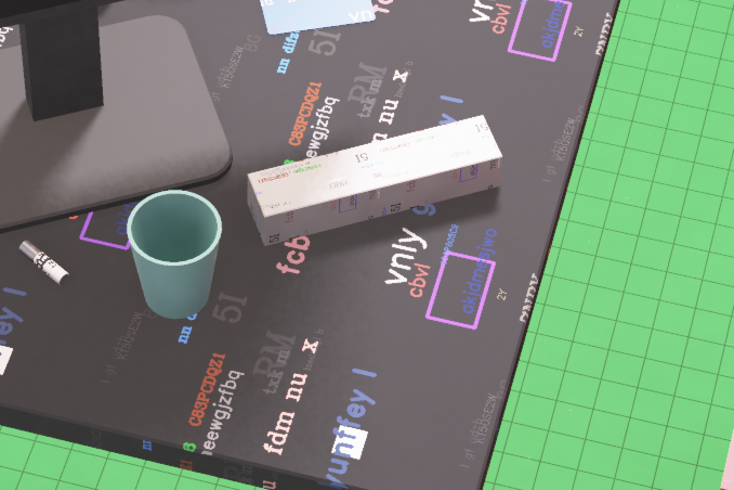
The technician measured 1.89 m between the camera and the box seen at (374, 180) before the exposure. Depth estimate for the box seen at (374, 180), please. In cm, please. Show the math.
Depth ≈ 189.0 cm, as given
Answer: 189.0 cm
